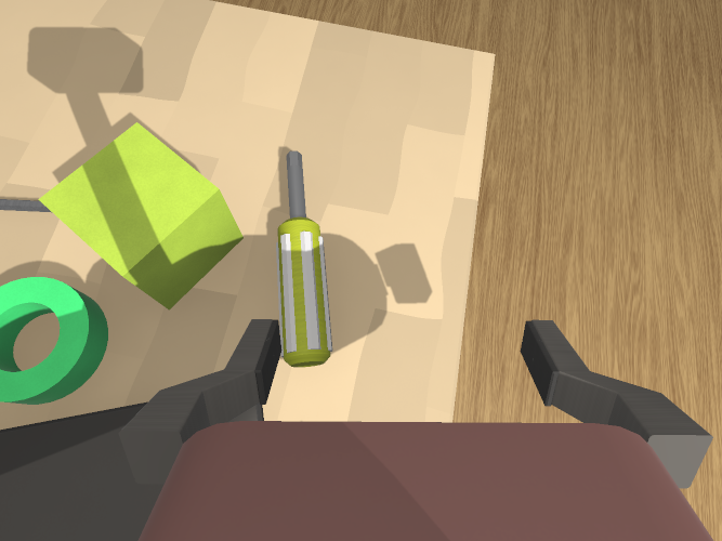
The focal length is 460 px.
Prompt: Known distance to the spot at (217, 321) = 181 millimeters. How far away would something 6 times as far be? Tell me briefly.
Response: It works out to 1086 millimeters.

